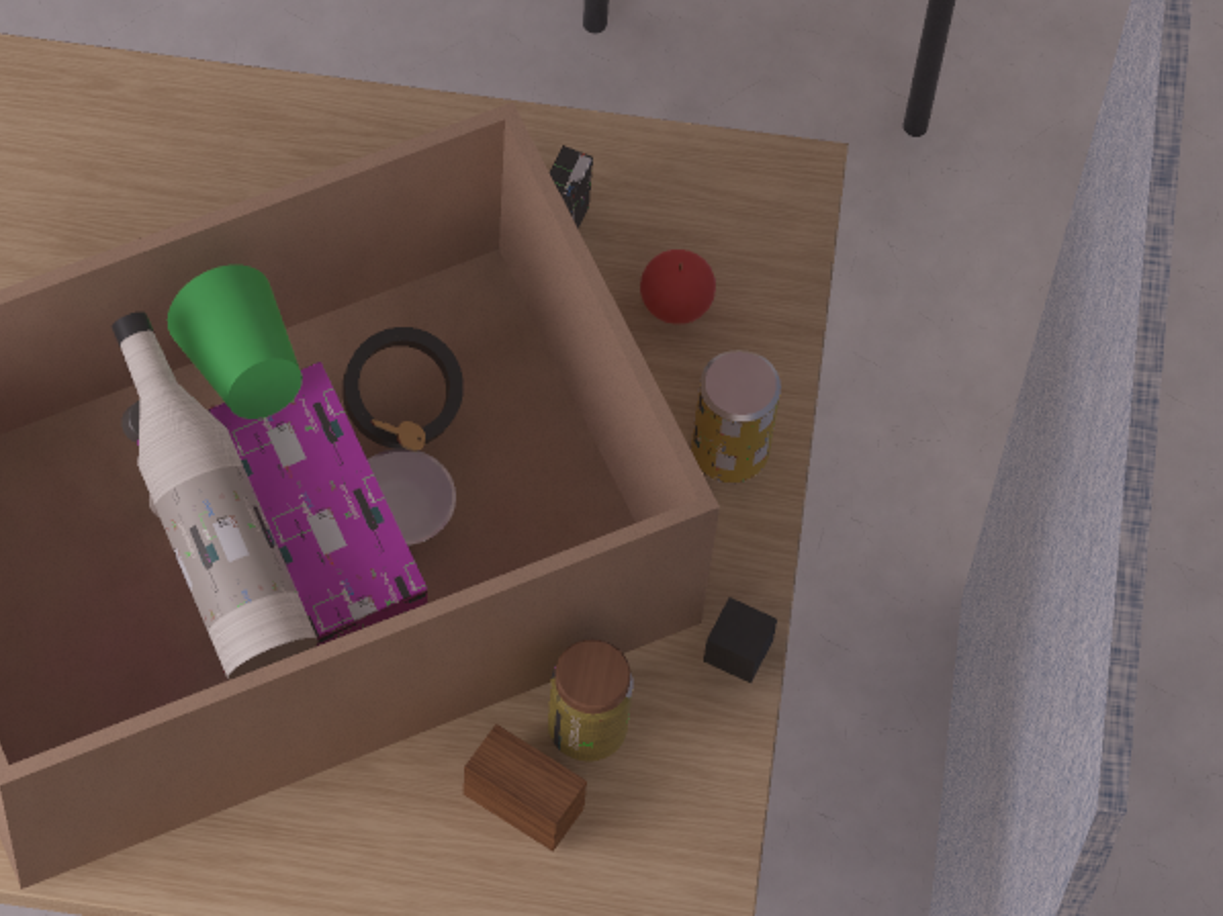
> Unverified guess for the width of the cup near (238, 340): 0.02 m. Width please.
That'd be about 0.08 m.
